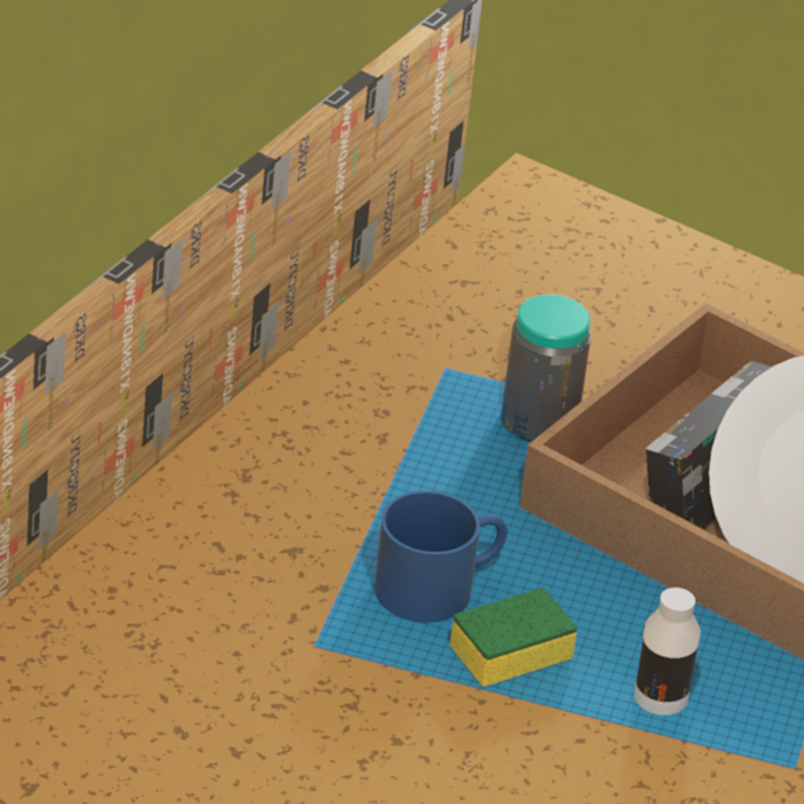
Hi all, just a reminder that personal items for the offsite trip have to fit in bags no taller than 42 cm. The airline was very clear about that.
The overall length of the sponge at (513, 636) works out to 11 cm.
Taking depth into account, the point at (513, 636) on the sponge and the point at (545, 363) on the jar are 33 cm apart.
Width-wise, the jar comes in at 7 cm.
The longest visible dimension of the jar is 14 cm.
